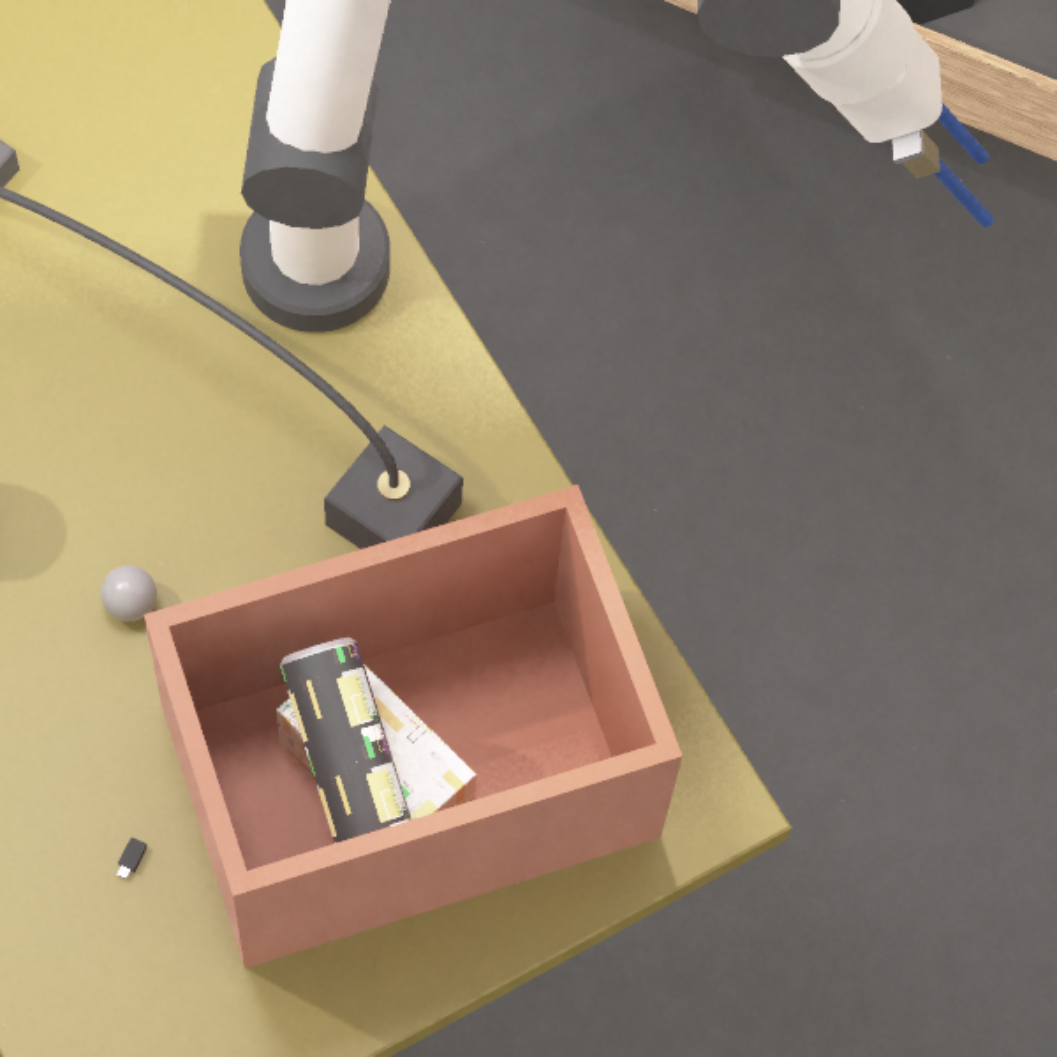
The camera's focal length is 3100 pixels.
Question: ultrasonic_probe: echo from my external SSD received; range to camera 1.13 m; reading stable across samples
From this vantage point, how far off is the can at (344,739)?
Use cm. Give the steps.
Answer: Physical size ≈ 5.2 cm
Edge pixels: (307, 750), (383, 726)
Apparent size = √((383 − 307)² + (750 − 726)²) = 80 px
Depth = focal length × physical size ÷ apparent size = 3100 × 5.2 ÷ 80 = 201.5 cm
